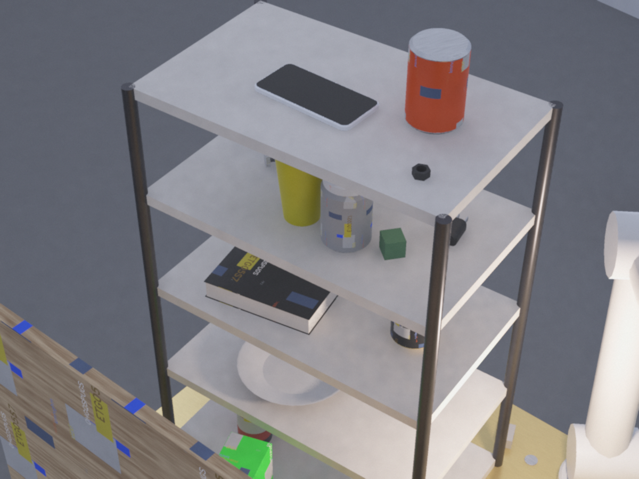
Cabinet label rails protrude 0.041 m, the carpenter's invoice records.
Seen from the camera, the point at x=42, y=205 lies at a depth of 3.64 m.
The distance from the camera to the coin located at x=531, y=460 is 1.91 m.
